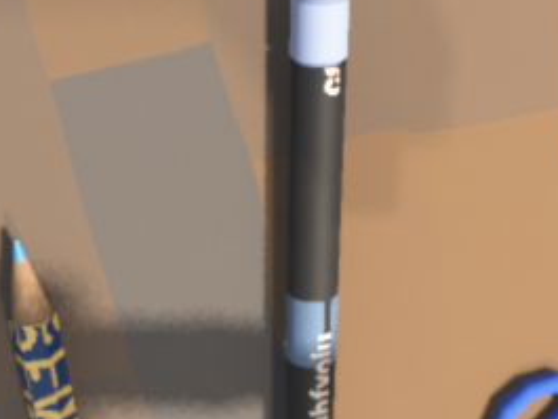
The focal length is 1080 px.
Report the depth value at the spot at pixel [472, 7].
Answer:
about 182 mm
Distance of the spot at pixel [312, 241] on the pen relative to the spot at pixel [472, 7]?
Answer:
about 48 mm
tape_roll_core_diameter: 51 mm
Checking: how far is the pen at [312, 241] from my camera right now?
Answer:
about 187 mm
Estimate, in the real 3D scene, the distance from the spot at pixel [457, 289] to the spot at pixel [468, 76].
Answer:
about 41 mm
